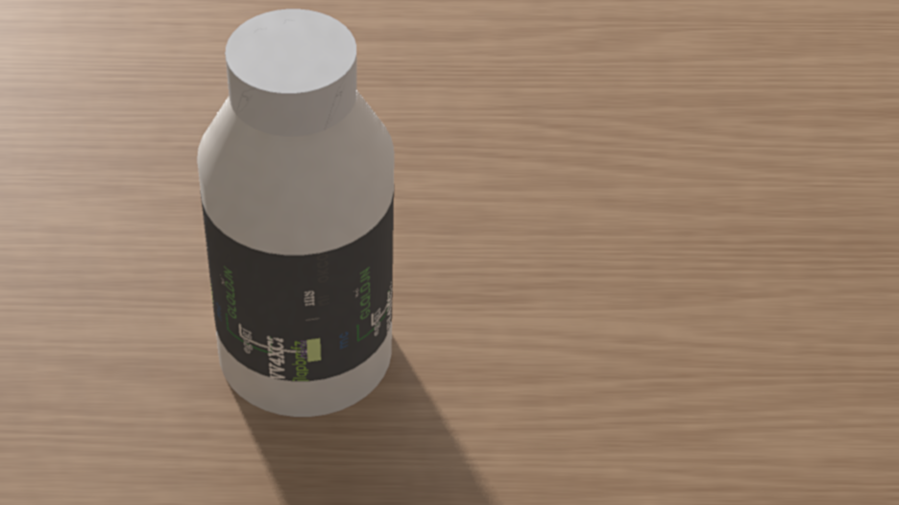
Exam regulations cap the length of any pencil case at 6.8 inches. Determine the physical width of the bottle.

The bottle has a width of 2 inches.

